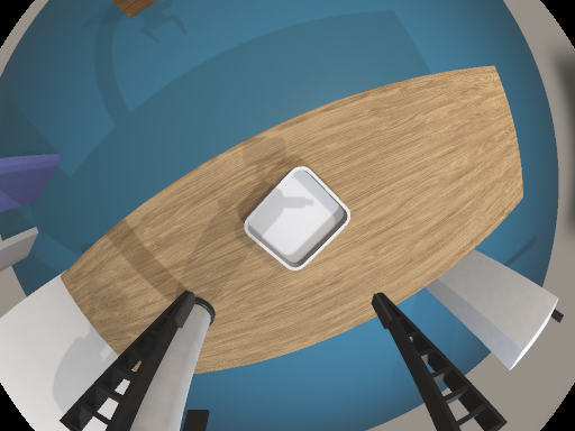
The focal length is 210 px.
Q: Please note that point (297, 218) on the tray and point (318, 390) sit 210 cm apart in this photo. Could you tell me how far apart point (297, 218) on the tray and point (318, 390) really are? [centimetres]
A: 210 cm
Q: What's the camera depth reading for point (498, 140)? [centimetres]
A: approx. 40.7 cm
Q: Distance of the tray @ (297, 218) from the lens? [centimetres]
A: approx. 42.5 cm
